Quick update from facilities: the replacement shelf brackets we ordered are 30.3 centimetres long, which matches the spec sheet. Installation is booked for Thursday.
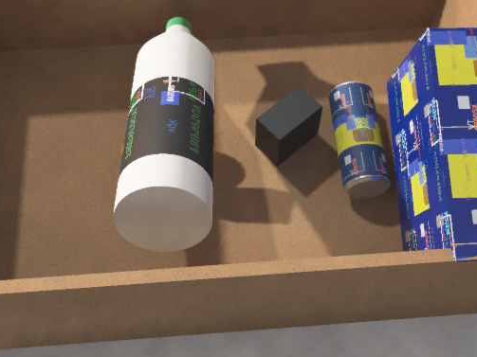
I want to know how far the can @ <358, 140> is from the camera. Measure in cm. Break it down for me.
True span ~ 5.2 cm
Endpoints: (336, 144), (381, 135)
Span in the image = sqrt((381 - 336)**2 + (144 - 135)**2) = 46 px
Focal length ~ 730 px
Distance = focal length * true span / span in the image = 730 * 5.2 / 46 = 82.5 cm
